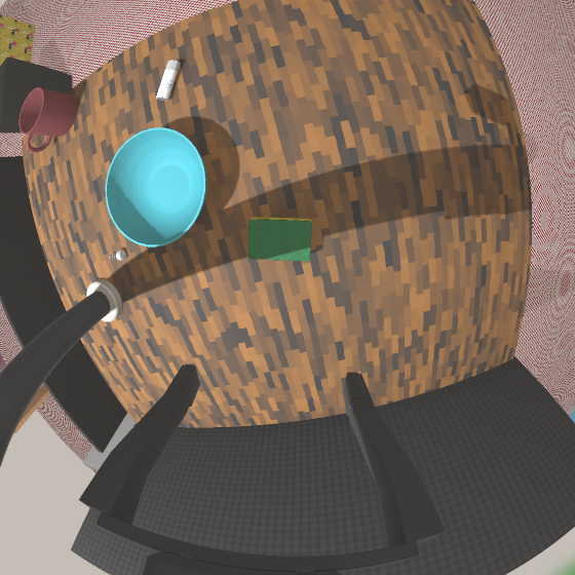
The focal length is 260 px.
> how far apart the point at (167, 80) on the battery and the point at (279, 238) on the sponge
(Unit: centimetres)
31.9cm
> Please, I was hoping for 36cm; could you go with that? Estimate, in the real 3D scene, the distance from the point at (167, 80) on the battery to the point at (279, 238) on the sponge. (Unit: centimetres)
31.9cm
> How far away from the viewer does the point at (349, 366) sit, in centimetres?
47.3cm
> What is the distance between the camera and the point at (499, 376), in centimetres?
44.5cm
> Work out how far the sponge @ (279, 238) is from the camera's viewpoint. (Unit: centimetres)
35.1cm
